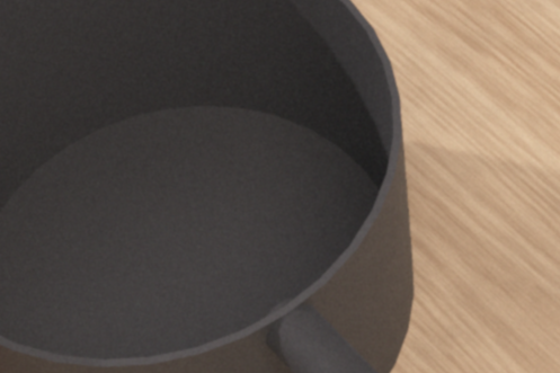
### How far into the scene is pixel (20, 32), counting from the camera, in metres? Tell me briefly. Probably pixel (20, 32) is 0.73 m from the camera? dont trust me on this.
Its depth is about 0.871 m.

